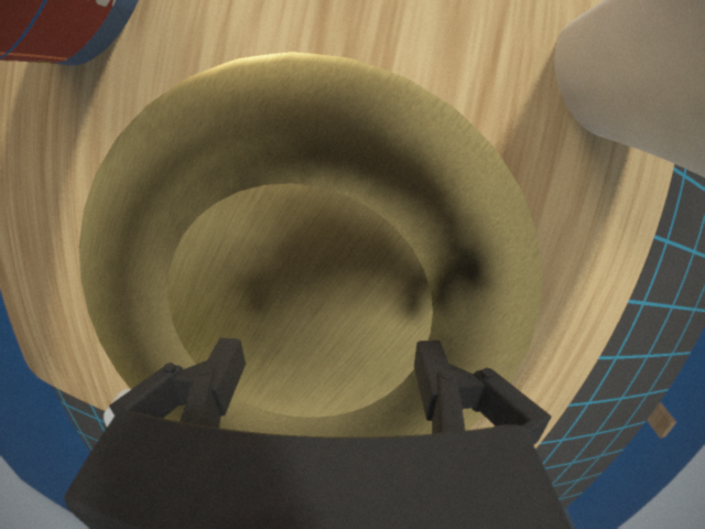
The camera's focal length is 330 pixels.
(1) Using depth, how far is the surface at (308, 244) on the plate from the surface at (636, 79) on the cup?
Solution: 5.2 in
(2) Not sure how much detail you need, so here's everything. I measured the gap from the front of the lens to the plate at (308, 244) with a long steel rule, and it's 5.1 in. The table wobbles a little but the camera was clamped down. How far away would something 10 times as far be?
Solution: 51 in
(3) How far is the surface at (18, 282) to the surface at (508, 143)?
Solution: 12.2 in
